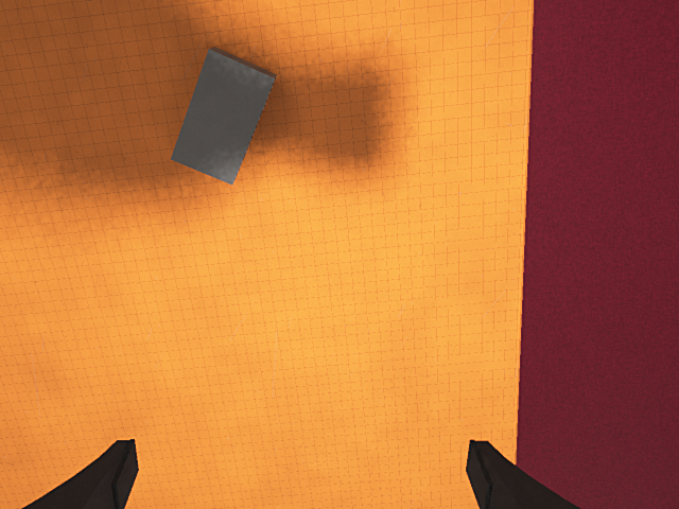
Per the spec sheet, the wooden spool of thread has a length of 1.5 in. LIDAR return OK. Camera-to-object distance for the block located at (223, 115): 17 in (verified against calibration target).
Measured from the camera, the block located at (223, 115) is 17 in away.
